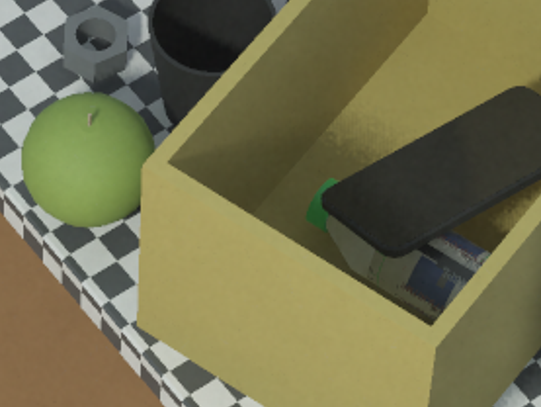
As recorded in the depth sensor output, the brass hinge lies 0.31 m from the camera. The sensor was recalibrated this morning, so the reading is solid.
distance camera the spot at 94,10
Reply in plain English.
Measured from the camera, the spot at 94,10 is 2.85 m away.
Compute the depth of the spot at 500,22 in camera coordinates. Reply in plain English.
Measured from the camera, the spot at 500,22 is 2.84 m away.
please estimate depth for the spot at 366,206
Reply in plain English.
The depth of the spot at 366,206 is 2.73 m.
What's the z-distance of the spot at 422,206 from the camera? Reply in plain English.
The z-distance from the camera to the spot at 422,206 is 2.73 m.
